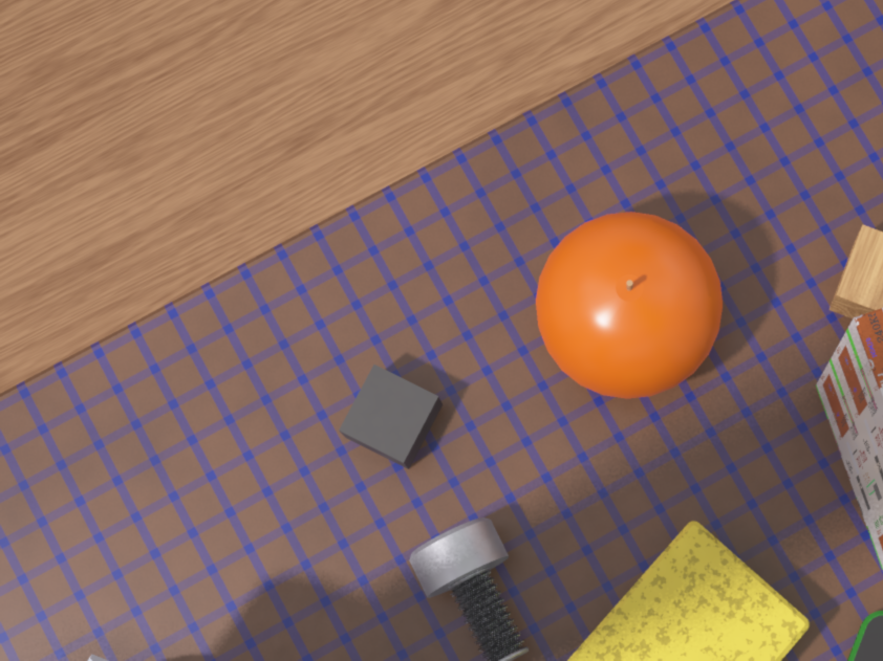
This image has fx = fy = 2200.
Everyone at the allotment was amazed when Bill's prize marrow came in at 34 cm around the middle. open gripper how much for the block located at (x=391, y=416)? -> About 3.4 cm across.
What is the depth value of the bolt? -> 91.6 cm from the camera.
